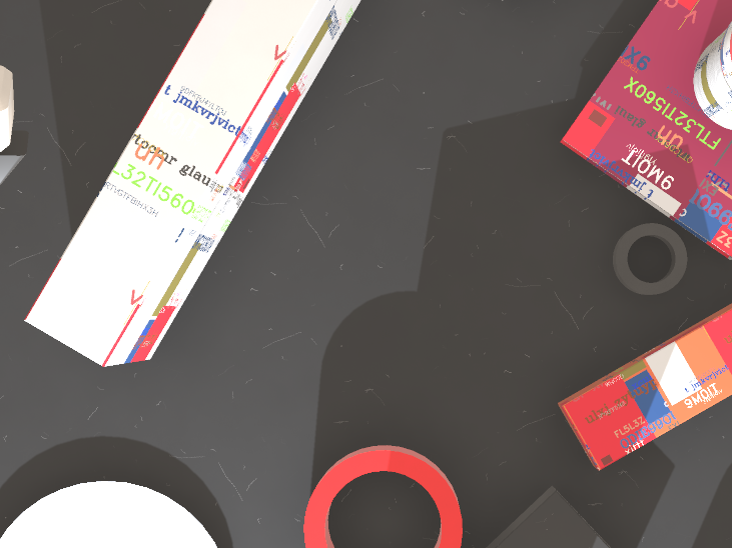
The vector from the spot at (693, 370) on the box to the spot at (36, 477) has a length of 44.5 centimetres.
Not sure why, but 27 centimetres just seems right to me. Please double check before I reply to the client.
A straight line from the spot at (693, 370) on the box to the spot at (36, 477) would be 44.5 centimetres long.
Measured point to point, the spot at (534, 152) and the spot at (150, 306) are 29.7 centimetres apart.
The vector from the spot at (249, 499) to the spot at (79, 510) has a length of 11.3 centimetres.
